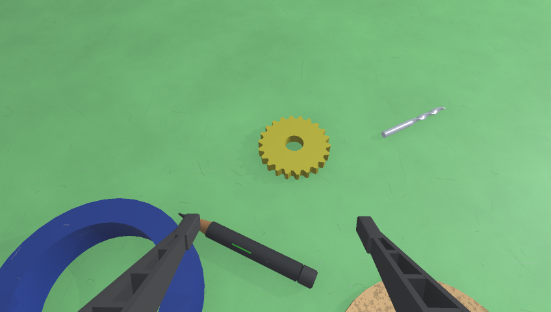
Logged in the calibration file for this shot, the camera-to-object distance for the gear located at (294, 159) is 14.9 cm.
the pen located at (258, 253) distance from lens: 12.2 cm.
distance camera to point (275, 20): 22.5 cm.
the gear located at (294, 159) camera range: 14.9 cm.
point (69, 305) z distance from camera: 11.9 cm.
